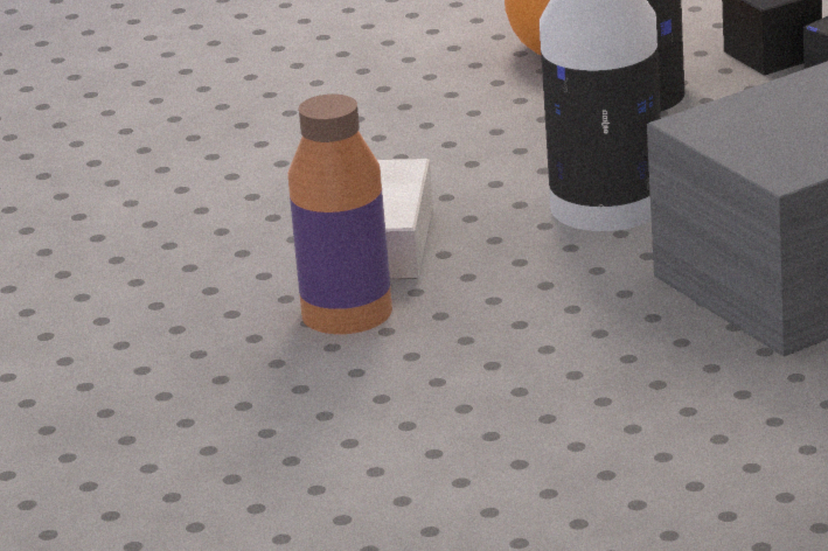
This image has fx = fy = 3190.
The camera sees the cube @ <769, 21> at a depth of 1.9 m.
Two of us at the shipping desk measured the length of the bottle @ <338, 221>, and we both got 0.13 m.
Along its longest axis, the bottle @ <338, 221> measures 0.13 m.
